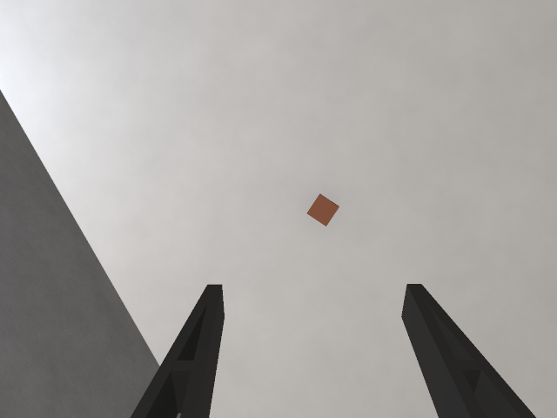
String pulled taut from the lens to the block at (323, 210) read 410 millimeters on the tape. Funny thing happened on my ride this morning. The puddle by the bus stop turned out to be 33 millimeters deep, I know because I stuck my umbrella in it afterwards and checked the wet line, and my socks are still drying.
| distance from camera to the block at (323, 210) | 410 millimeters |
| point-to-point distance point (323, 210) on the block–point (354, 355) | 159 millimeters |
